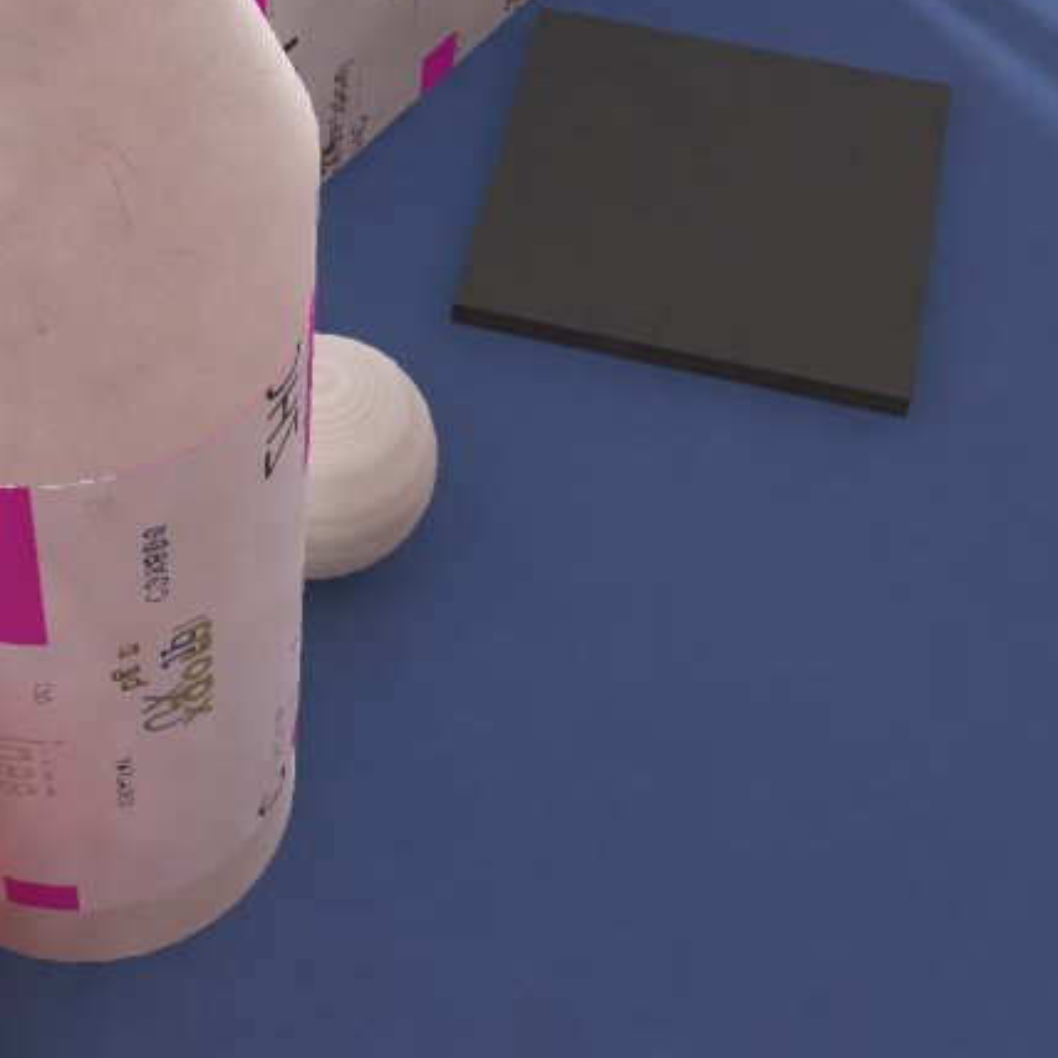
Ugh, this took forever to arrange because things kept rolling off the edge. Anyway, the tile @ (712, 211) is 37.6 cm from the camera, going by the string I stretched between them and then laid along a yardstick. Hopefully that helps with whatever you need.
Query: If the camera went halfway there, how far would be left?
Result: 18.8 cm
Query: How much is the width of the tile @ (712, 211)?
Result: 7.3 cm
